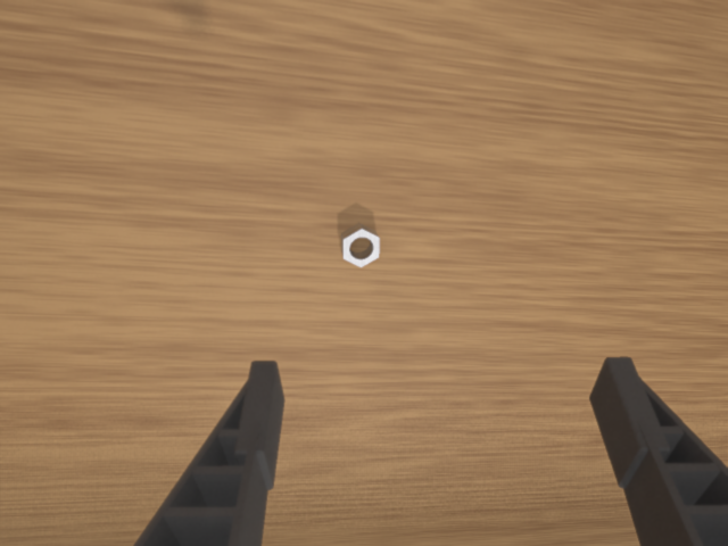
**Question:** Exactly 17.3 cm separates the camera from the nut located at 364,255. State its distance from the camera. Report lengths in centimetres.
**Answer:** 17.3 cm.

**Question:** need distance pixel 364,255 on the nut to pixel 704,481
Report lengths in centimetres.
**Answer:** ~10.5 cm.

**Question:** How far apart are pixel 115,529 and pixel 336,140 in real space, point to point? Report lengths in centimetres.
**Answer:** ~16.1 cm.

